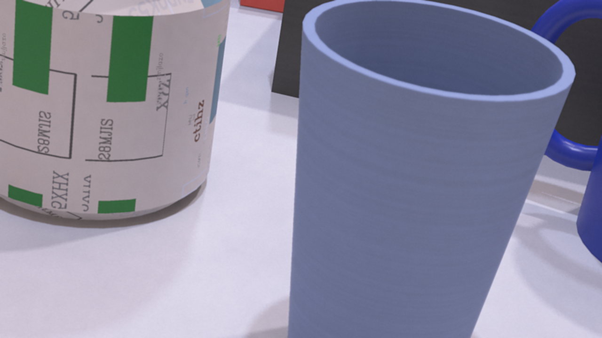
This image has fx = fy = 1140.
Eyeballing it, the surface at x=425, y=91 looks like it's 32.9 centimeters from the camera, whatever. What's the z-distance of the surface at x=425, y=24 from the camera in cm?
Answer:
Approximately 32 centimeters
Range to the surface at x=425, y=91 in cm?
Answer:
Approximately 25.9 centimeters
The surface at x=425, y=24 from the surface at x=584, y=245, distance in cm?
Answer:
Approximately 14 centimeters
